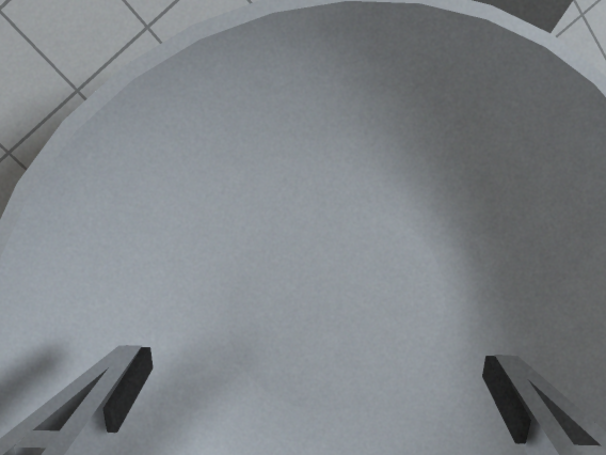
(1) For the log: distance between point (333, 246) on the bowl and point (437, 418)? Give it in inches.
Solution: 3.1
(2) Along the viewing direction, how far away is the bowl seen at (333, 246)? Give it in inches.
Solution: 5.9
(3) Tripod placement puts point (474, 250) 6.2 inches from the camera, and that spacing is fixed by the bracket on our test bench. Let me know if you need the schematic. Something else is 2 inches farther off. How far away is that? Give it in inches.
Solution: 8.2
